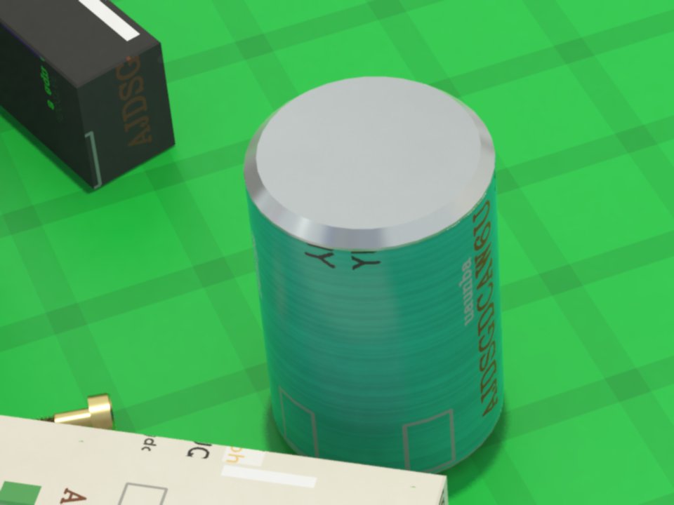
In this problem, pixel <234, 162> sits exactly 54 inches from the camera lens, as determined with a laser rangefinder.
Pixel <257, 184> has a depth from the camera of 45 inches.
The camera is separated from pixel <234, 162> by 54 inches.
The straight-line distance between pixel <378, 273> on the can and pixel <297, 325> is 2 inches.
